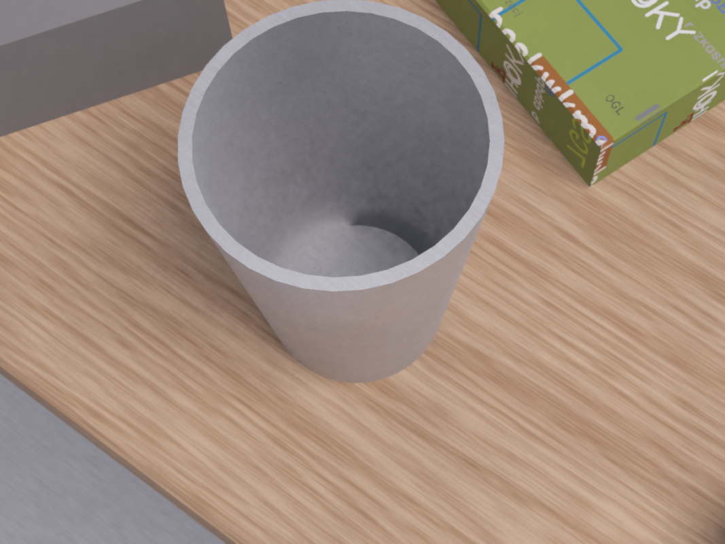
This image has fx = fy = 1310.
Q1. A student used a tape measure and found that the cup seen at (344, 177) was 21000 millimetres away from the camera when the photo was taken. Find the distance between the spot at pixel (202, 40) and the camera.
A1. about 377 millimetres

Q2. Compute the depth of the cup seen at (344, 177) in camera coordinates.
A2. That 21000 millimetres doesn't fit this picture. I'd estimate 343 millimetres.

